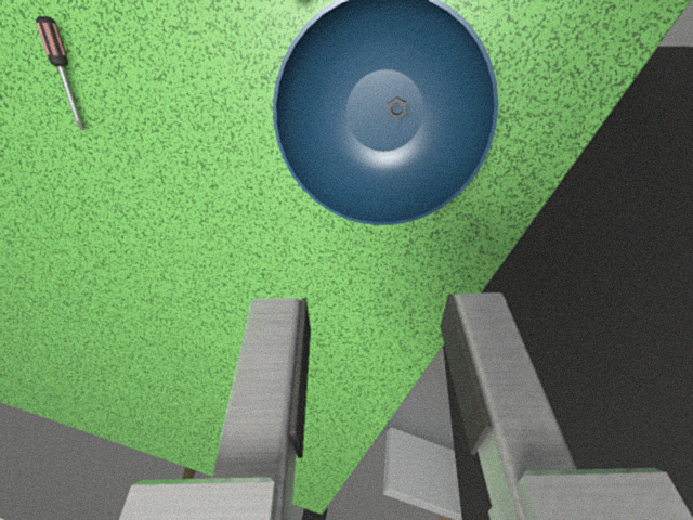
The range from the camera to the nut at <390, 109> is 333 mm.
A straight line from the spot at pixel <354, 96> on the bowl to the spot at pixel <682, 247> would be 582 mm long.
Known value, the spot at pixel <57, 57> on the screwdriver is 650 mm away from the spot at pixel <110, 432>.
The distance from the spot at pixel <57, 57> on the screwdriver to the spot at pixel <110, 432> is 650 mm.
